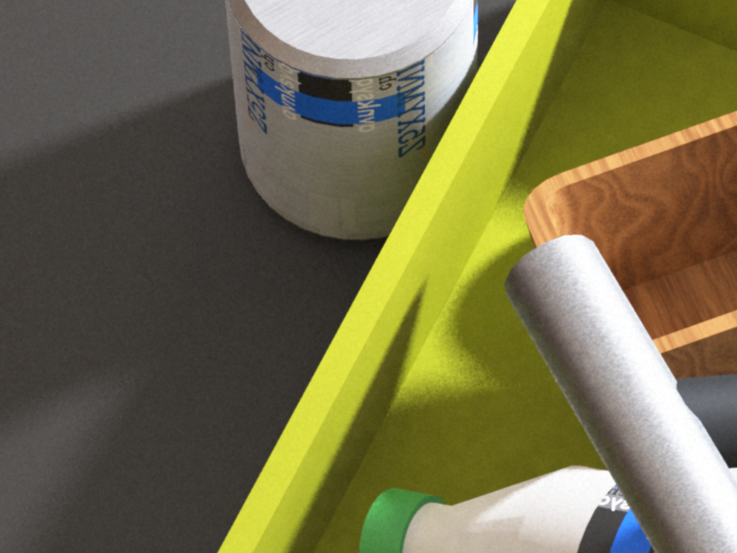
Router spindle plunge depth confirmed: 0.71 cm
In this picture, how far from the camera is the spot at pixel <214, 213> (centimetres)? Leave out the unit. 128
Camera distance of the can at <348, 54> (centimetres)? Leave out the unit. 117.8
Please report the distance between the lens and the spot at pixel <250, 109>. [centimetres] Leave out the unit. 123
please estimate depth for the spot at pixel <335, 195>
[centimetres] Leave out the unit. 124.5
